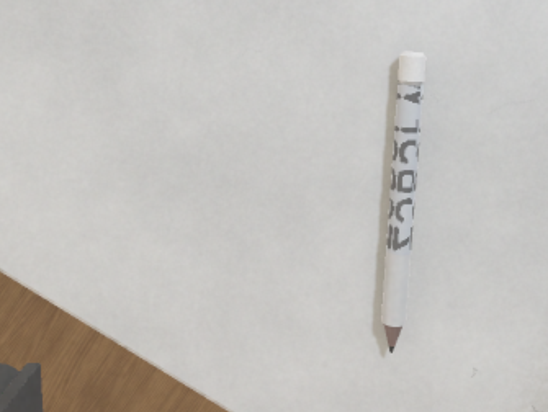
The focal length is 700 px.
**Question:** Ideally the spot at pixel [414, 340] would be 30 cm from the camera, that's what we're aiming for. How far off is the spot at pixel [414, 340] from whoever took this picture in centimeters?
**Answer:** It's about 21.6 cm away.

